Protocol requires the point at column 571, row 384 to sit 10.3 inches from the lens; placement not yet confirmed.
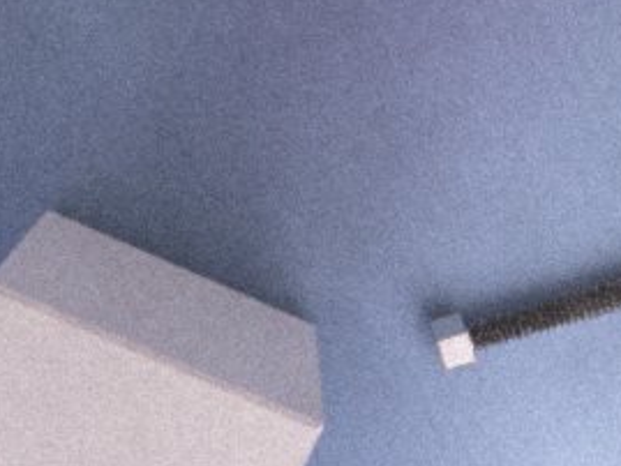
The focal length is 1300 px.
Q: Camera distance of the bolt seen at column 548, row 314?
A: 9.5 inches
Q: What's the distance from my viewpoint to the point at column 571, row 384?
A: 9.9 inches
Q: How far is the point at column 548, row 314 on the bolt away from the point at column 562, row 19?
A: 2.1 inches
